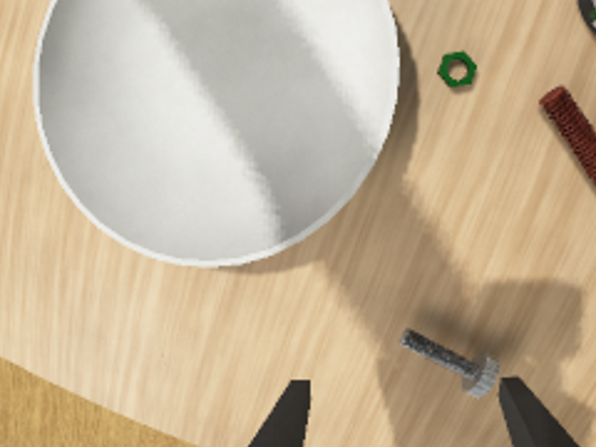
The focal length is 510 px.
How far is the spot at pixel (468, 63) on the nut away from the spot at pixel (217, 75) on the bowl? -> 120 millimetres.
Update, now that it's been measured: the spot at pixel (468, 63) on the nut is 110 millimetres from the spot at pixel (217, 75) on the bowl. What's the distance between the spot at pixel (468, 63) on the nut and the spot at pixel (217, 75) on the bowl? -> 110 millimetres.
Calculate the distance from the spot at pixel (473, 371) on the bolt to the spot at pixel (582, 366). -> 67 millimetres.
